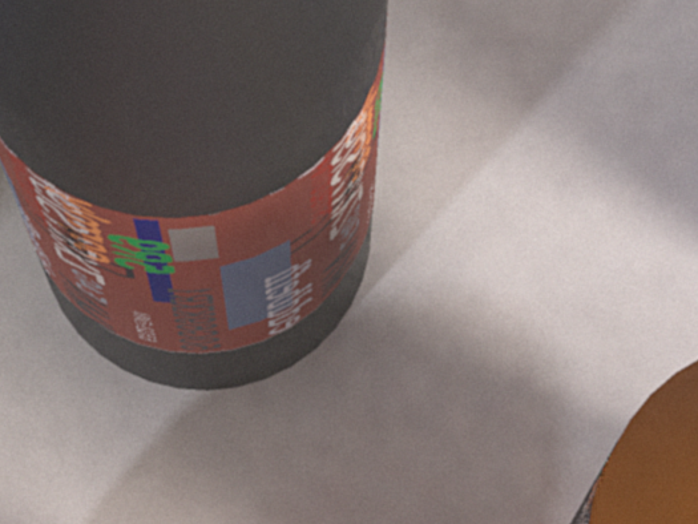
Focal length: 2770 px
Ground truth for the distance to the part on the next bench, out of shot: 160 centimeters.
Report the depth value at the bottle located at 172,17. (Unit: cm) The bottle located at 172,17 has a depth from the camera of 41.7 centimeters.
